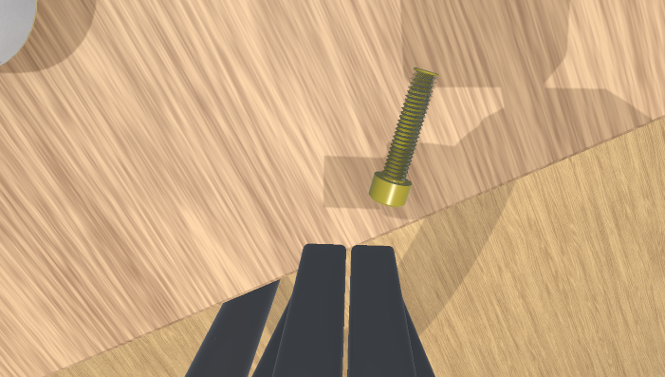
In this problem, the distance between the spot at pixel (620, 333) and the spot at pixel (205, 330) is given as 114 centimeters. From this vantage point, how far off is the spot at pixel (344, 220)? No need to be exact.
Approximately 22 centimeters.
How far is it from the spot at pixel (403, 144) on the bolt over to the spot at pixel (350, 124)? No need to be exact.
Approximately 3 centimeters.
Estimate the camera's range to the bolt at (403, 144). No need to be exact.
Approximately 20 centimeters.
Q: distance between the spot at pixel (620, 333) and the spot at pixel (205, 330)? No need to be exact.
114 centimeters.
